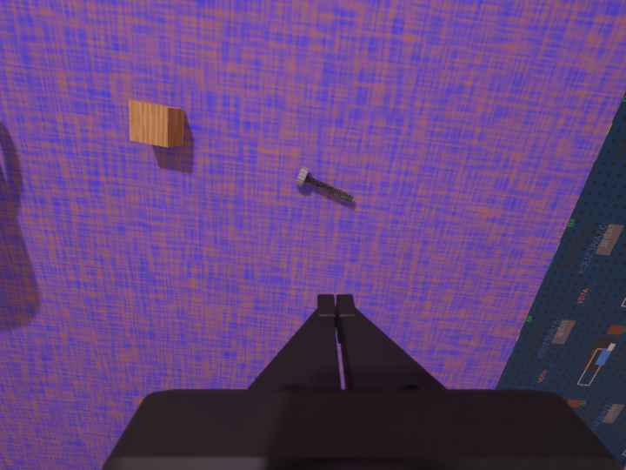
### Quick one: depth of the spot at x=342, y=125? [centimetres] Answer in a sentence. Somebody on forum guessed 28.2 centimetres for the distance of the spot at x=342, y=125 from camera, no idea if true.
Its depth is about 20.9cm.

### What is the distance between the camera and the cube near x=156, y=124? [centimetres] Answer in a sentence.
The depth is 18.7cm.

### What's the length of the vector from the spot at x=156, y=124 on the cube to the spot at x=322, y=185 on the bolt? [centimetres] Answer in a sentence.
They're about 11.4cm apart.

